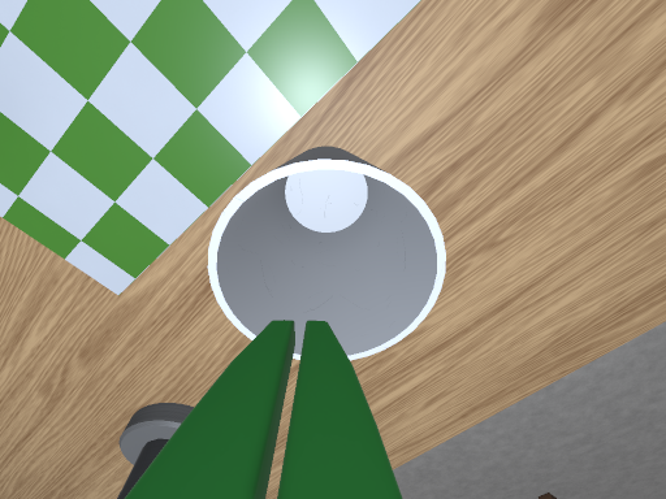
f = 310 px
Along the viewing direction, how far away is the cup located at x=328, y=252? The depth of the cup located at x=328, y=252 is 188 mm.
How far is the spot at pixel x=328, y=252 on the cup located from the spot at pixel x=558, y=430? Straight-line distance, the spot at pixel x=328, y=252 on the cup to the spot at pixel x=558, y=430: 2159 mm.
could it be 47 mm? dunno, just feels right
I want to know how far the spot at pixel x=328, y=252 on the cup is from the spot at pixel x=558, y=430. The vector from the spot at pixel x=328, y=252 on the cup to the spot at pixel x=558, y=430 has a length of 2159 mm.
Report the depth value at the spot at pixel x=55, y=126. Relative to the camera, the spot at pixel x=55, y=126 sits at a depth of 176 mm.
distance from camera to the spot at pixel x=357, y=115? The camera is separated from the spot at pixel x=357, y=115 by 177 mm.
